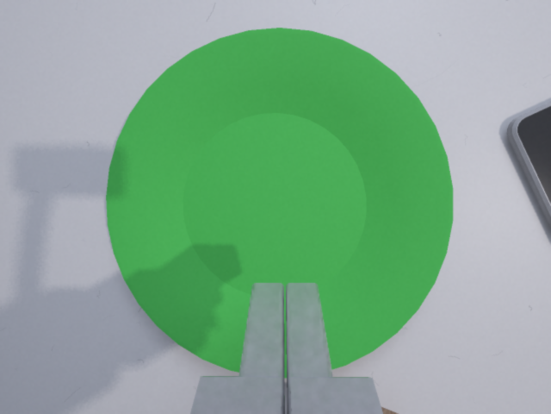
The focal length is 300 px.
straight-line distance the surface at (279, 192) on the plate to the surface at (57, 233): 17.7 cm.
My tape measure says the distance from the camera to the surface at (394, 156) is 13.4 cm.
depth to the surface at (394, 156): 13.4 cm.
